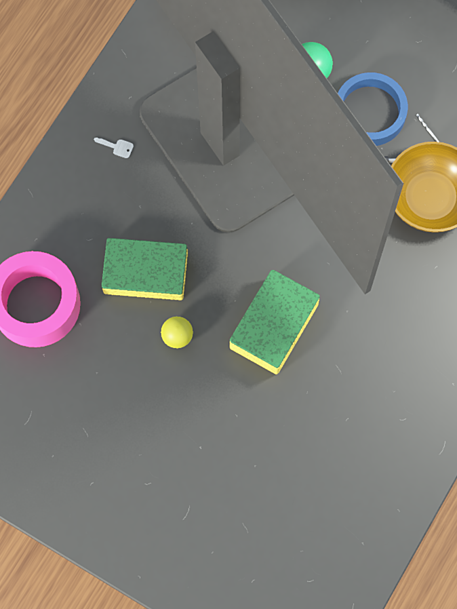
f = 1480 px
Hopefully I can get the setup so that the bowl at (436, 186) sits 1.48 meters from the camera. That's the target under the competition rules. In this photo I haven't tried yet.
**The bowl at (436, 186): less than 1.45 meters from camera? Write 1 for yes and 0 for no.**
0

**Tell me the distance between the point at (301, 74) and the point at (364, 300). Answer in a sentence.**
A string stretched from the point at (301, 74) to the point at (364, 300) would measure 0.48 meters.

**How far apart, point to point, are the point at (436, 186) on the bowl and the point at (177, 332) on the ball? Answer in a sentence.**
A straight line from the point at (436, 186) on the bowl to the point at (177, 332) on the ball would be 0.39 meters long.

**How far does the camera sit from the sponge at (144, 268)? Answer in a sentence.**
Seen from the camera, the sponge at (144, 268) lies at a depth of 1.87 meters.

